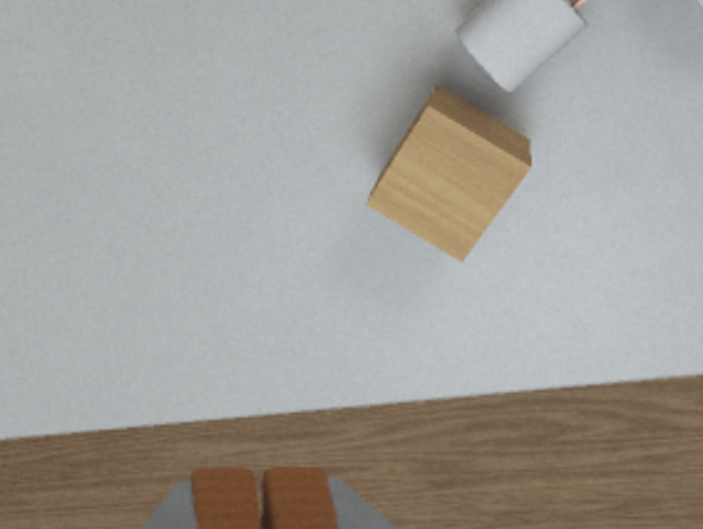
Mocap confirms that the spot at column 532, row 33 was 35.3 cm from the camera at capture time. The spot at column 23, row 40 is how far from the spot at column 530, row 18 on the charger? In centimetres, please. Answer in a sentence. A string stretched from the spot at column 530, row 18 on the charger to the spot at column 23, row 40 would measure 20.1 cm.
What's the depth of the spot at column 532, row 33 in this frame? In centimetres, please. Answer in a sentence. Seen from the camera, the spot at column 532, row 33 lies at a depth of 35.3 cm.
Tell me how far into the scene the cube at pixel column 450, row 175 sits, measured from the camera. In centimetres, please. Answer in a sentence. Relative to the camera, the cube at pixel column 450, row 175 sits at a depth of 36 cm.
